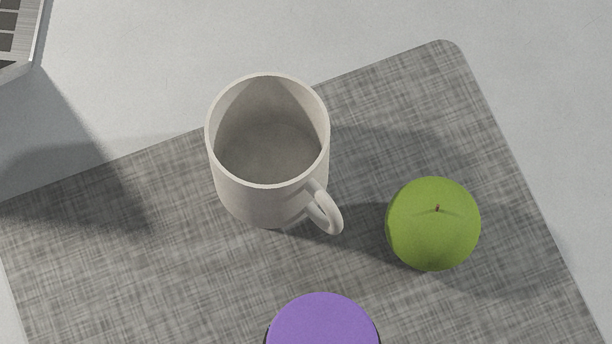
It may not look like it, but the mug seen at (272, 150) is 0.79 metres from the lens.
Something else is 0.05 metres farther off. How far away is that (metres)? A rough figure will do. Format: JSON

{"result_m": 0.84}

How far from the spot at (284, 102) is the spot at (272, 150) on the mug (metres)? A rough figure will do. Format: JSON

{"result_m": 0.04}

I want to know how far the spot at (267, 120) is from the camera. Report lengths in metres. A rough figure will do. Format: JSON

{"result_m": 0.79}

